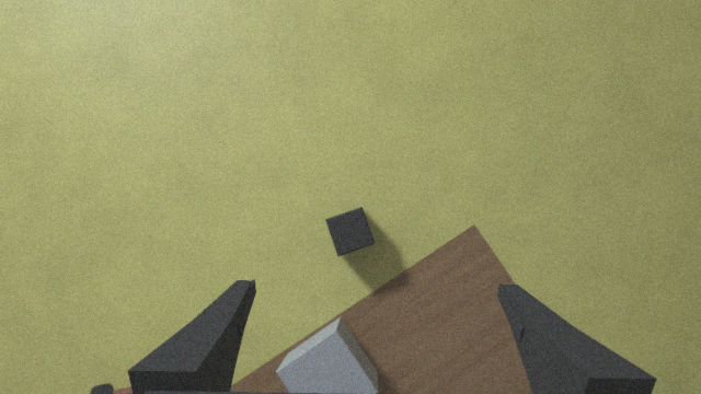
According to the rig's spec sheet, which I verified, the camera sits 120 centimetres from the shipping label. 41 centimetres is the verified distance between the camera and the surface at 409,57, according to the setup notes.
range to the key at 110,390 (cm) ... 39
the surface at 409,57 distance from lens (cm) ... 41
